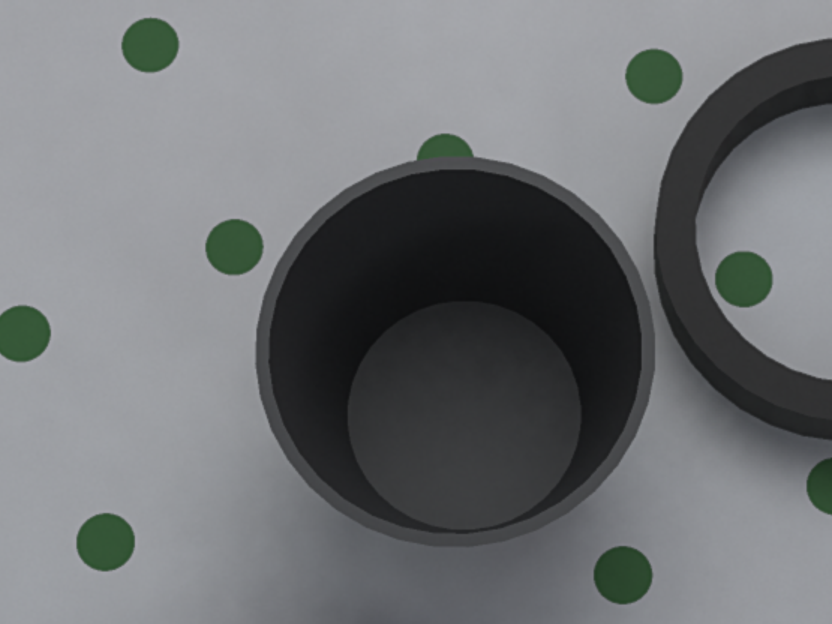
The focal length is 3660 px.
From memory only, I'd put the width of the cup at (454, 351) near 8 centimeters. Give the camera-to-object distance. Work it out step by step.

Physical span ≈ 8.9 cm
Edge pixels: (257, 351), (654, 351)
Span in pixels = 654 - 257 = 397 px
Distance from the camera = focal length * physical span / span in pixels = 3660 * 8.9 / 397 = 82.1 cm
